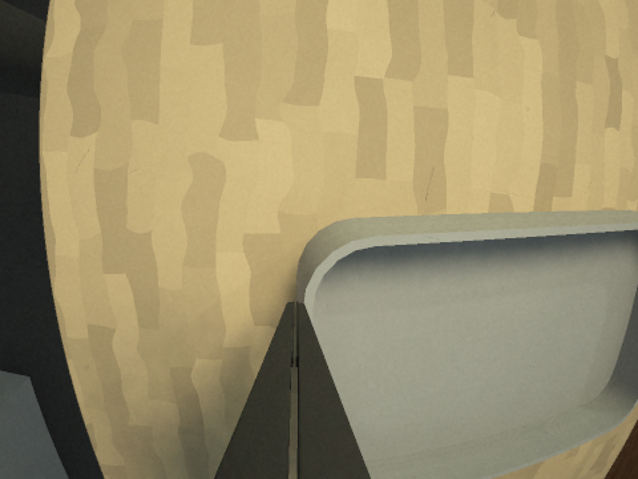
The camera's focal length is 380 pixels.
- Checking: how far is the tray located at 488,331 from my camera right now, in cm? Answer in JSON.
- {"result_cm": 20.8}
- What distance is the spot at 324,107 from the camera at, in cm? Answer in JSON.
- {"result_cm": 17}
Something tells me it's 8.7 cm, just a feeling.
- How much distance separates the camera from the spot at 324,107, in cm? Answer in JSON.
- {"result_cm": 17}
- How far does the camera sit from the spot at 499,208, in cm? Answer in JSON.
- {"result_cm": 19.3}
